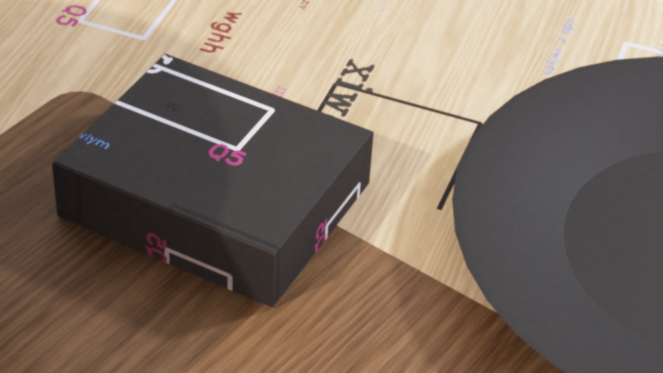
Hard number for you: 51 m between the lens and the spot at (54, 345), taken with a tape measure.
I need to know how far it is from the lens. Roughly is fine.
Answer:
Roughly 51 centimeters. The 51 m figure must have the wrong number or unit.
